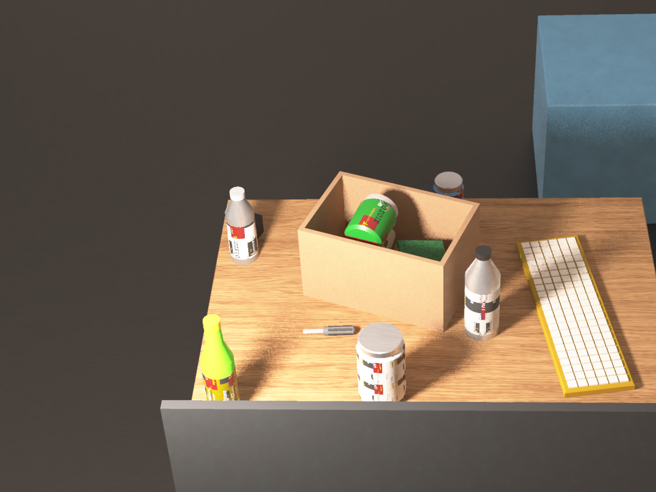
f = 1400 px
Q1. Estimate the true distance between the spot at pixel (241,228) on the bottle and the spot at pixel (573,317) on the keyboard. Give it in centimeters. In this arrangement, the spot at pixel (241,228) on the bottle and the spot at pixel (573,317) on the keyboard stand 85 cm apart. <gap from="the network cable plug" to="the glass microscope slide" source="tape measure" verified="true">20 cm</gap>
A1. 85 cm

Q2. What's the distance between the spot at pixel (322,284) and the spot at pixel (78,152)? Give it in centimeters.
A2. 238 cm

